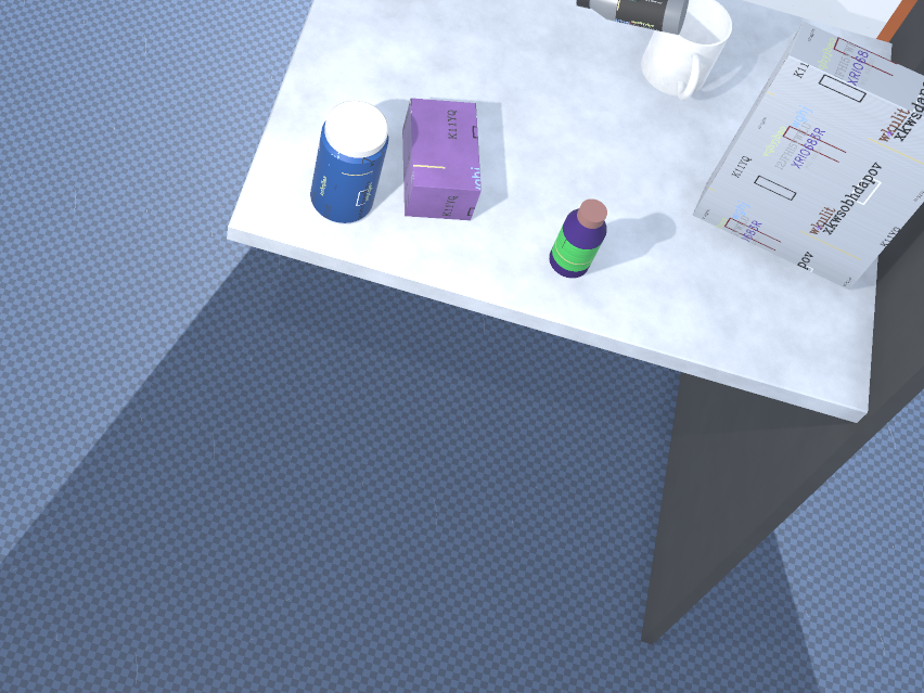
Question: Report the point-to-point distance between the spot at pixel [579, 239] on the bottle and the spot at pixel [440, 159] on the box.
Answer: Around 0.18 meters.

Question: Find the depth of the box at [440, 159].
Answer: It's about 1.57 meters away.

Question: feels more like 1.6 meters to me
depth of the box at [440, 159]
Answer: Roughly 1.57 meters.

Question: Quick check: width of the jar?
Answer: 0.07 meters wide.

